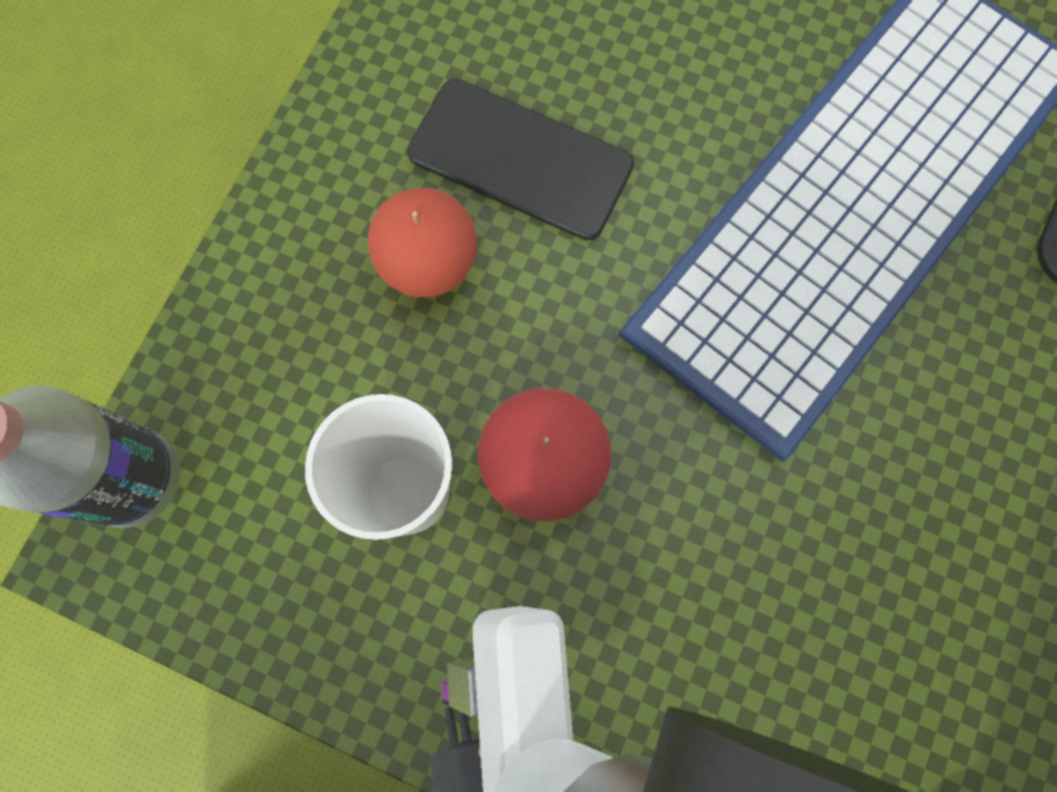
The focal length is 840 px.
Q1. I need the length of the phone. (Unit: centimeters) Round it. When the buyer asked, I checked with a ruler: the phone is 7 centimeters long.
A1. 7 centimeters.

